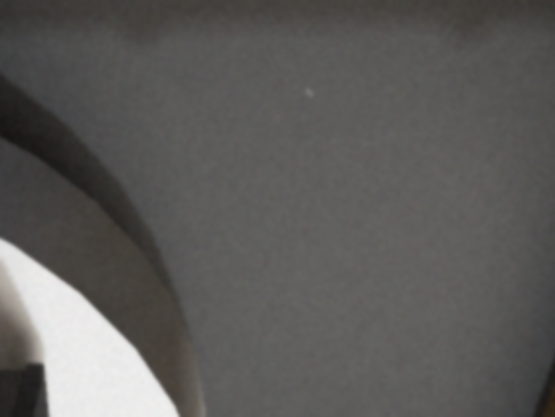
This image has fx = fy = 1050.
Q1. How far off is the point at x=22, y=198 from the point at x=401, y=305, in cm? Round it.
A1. Around 6 cm

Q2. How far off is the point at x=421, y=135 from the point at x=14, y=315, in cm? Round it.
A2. Around 6 cm

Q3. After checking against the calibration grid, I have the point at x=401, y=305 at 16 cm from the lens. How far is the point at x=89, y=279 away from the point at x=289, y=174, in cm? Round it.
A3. Around 3 cm

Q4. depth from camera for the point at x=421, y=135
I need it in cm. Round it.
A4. Around 15 cm

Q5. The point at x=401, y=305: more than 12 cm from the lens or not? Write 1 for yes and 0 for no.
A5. 1

